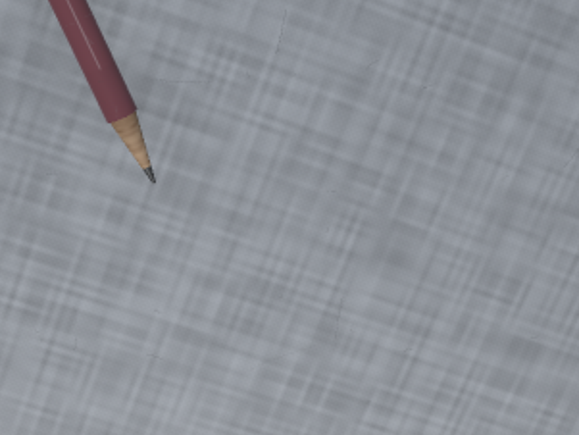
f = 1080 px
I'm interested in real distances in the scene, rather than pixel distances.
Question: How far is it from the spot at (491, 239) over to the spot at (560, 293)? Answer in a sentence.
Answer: The spot at (491, 239) and the spot at (560, 293) are 1.3 inches apart.

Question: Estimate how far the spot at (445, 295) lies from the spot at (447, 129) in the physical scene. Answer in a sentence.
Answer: The distance from the spot at (447, 129) to the spot at (445, 295) is 2.3 inches.

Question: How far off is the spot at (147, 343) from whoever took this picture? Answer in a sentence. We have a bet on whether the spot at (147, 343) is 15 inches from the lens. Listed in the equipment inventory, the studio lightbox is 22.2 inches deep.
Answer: Seen from the camera, the spot at (147, 343) lies at a depth of 14.4 inches.

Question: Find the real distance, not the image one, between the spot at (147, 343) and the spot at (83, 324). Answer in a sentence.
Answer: The direct distance between the spot at (147, 343) and the spot at (83, 324) works out to 0.9 inches.

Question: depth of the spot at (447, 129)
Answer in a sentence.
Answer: The z-distance from the camera to the spot at (447, 129) is 13.9 inches.

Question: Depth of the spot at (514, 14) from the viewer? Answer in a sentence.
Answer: The spot at (514, 14) sits 13.6 inches from the camera.

